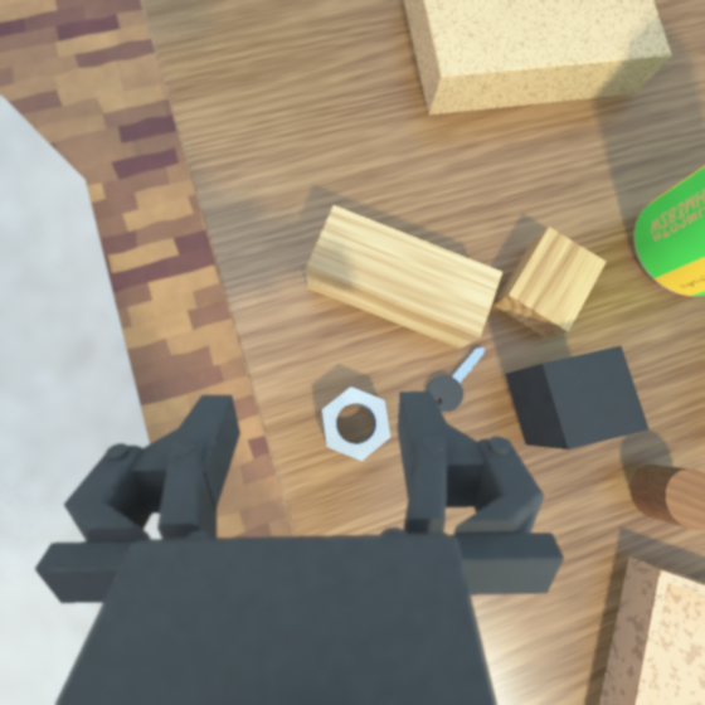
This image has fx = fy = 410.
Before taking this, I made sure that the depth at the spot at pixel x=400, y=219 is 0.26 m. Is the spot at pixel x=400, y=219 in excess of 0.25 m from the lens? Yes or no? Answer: yes
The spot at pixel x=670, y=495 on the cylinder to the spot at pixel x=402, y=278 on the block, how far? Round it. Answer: approximately 0.18 m
